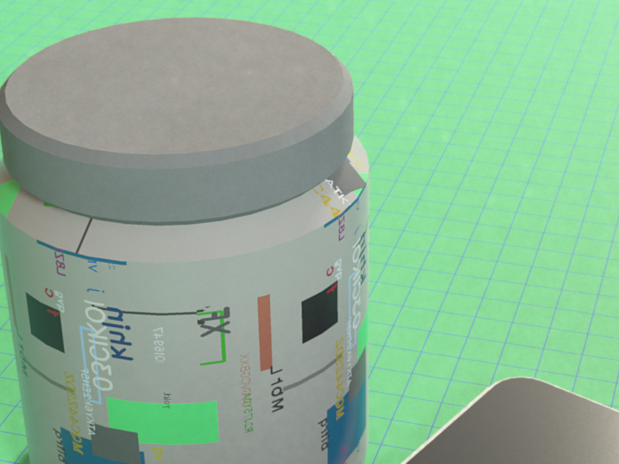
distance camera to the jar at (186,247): 27.6 centimeters.
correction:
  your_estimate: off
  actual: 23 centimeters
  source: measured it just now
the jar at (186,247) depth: 23 centimeters.
